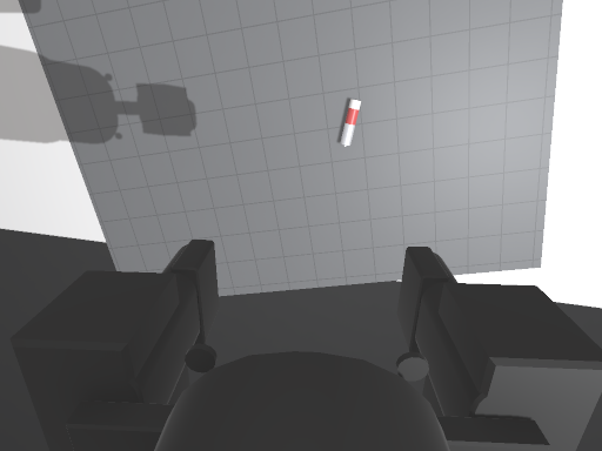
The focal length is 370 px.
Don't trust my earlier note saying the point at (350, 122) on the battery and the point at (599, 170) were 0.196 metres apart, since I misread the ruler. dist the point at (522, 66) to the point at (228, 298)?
roughly 1.318 metres

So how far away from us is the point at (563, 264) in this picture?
roughly 0.41 metres

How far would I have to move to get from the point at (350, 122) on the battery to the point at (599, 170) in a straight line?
roughly 0.253 metres

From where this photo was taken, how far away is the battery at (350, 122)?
roughly 0.363 metres

